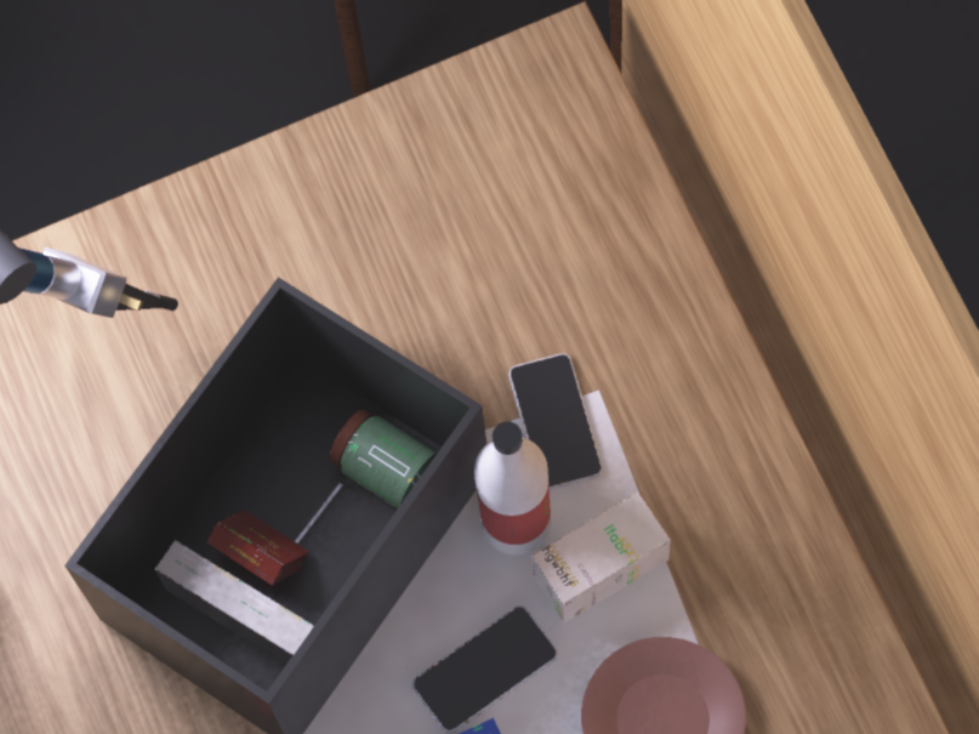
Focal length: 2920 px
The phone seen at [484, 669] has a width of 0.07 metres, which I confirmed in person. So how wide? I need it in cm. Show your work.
Actual size = 7.0 cm (your figure)
So the width is 7.0 cm.
